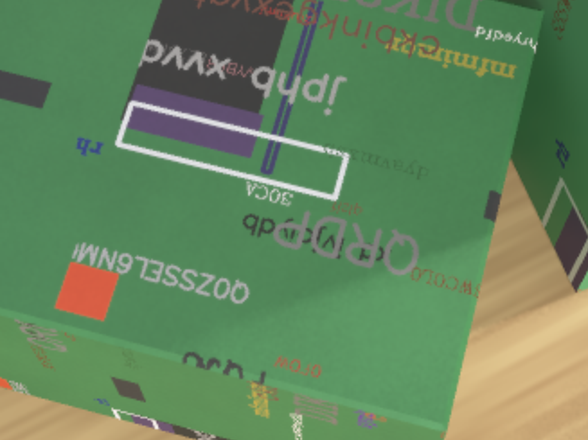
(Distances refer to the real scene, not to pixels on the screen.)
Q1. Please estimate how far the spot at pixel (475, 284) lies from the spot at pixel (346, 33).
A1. 0.041 meters

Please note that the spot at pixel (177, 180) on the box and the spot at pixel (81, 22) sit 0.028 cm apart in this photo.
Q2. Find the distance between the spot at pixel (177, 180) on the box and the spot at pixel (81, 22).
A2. Roughly 0.028 meters. The 0.028 cm figure must have the wrong number or unit.

